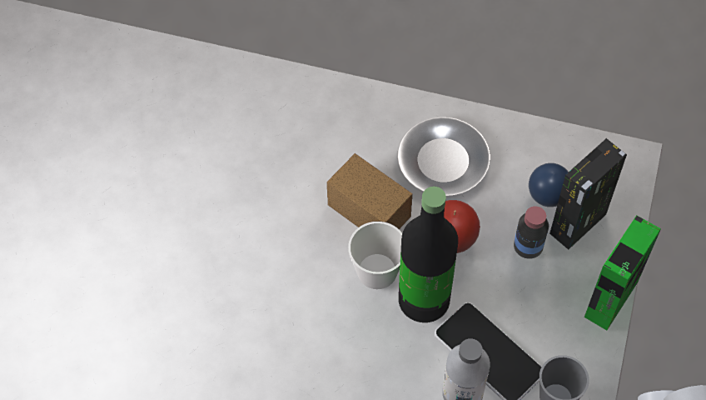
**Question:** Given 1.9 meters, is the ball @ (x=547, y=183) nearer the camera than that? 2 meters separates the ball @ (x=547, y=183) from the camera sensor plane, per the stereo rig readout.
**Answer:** no

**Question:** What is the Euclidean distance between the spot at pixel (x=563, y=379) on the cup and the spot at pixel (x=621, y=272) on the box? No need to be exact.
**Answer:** 0.2 meters

